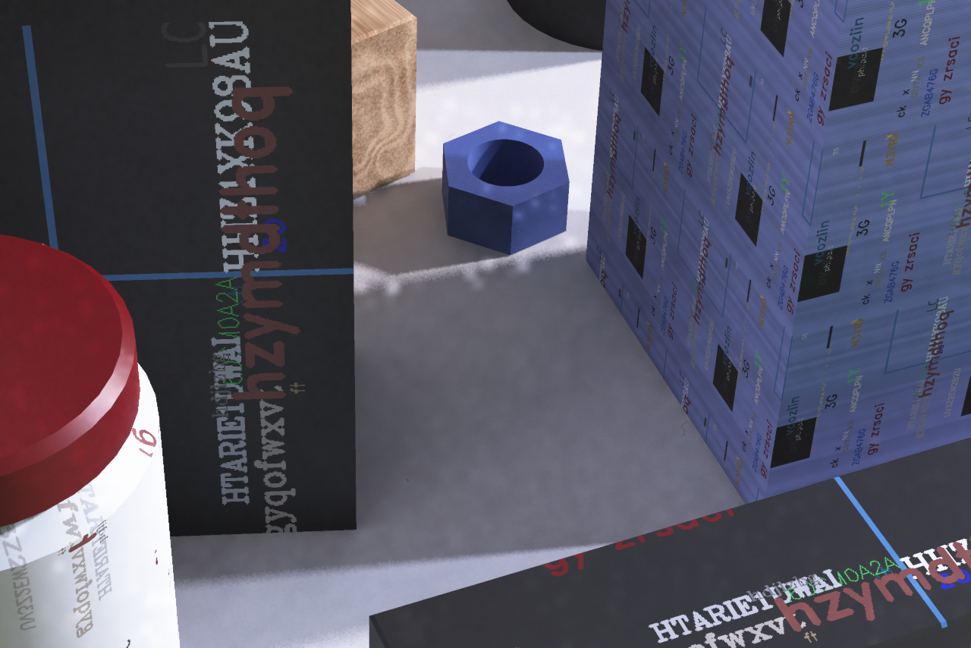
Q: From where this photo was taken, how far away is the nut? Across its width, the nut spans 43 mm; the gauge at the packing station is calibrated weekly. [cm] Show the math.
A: Physical span ≈ 4.3 cm (given)
Endpoints: (442, 188), (568, 188)
Apparent span = 568 − 442 = 126 px
Focal length ≈ 2260 px
Distance from the camera = focal length × physical span ÷ apparent span = 2260 × 4.3 ÷ 126 = 77.1 cm
